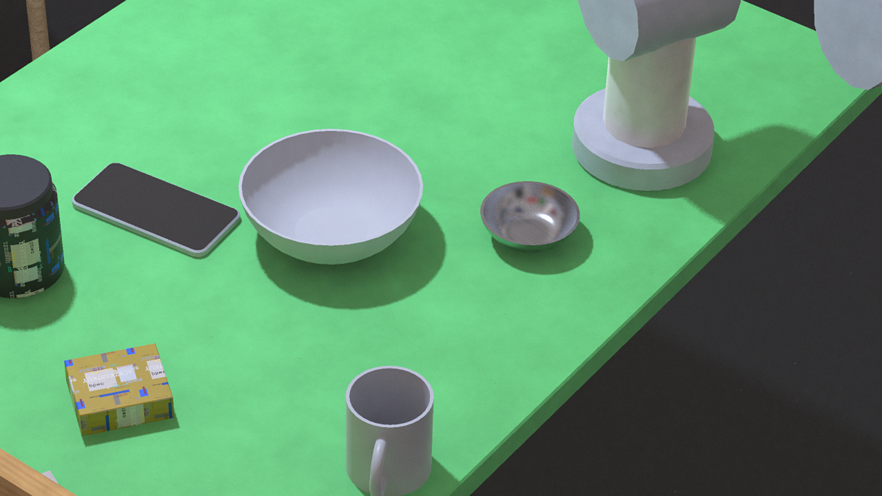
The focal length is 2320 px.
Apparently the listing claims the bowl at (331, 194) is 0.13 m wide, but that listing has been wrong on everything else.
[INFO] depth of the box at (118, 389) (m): 2.05
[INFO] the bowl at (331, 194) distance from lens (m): 2.29
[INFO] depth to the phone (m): 2.27
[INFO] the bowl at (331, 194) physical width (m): 0.17
